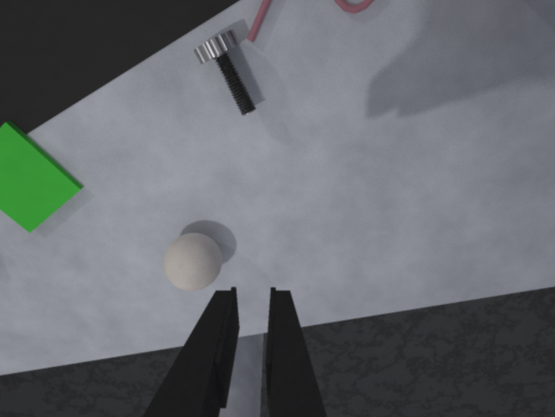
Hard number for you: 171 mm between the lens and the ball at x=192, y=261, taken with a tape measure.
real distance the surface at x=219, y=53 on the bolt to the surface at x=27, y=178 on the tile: 121 mm.
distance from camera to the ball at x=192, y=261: 171 mm.
